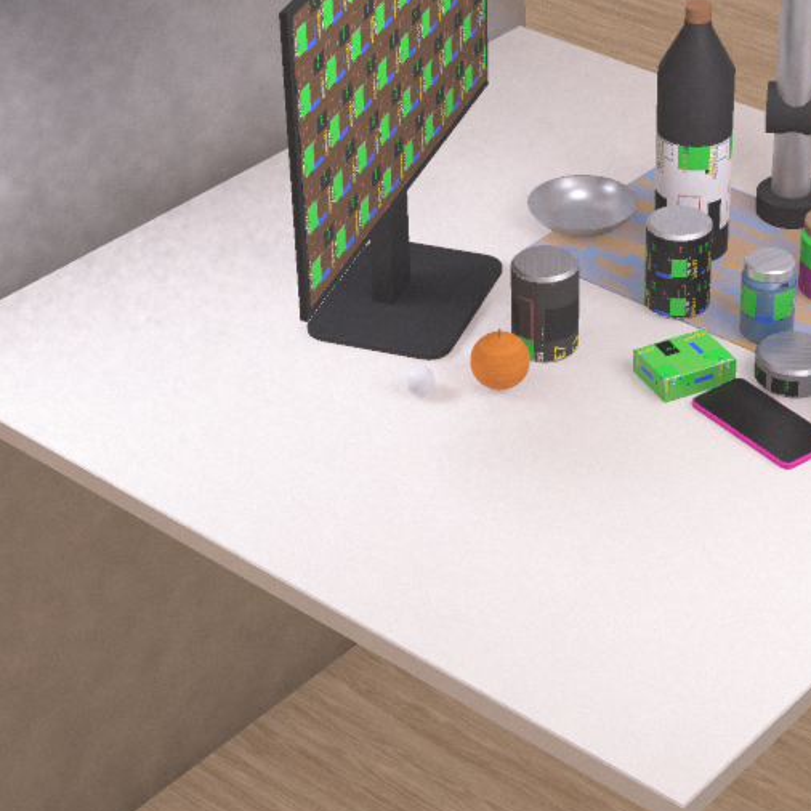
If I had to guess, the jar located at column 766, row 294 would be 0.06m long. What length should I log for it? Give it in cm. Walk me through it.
Depth: about 250.9 cm
Opposite edges: (766, 337), (770, 248)
Size in pixels = sqrt((770 - 766)^2 + (337 - 248)^2) = 89 px
Focal length: about 2300 px
Physical size = depth * size in pixels / focal length = 250.9 * 89 / 2300 = 9.7 cm
